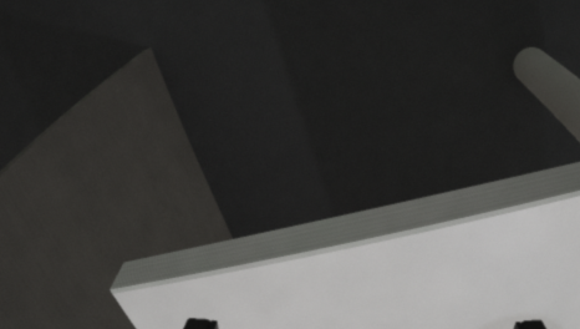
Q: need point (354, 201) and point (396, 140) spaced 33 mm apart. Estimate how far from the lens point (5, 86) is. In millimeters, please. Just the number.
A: 1193
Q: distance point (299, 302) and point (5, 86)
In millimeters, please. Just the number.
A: 1256
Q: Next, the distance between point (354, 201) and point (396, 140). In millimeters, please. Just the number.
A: 202
